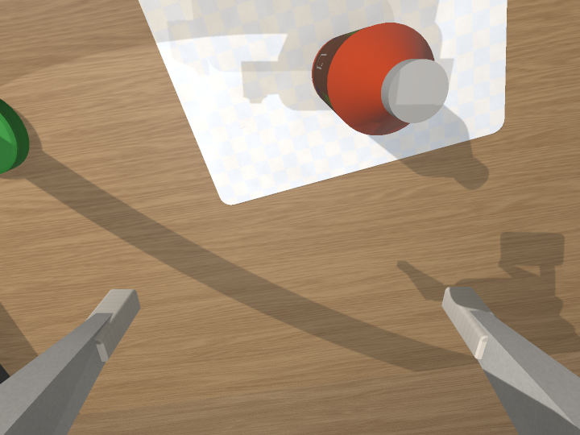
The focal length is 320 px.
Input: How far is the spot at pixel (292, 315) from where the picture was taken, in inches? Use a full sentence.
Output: The camera sees the spot at pixel (292, 315) at a depth of 19.3 in.
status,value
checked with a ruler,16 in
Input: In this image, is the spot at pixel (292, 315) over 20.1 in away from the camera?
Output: no
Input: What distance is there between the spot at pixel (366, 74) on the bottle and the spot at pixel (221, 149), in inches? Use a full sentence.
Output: As the crow flies, the spot at pixel (366, 74) on the bottle to the spot at pixel (221, 149) is 7.2 in.
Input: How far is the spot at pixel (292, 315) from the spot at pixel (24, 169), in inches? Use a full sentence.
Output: In the real scene, the spot at pixel (292, 315) and the spot at pixel (24, 169) are separated by 12.7 in, point to point.
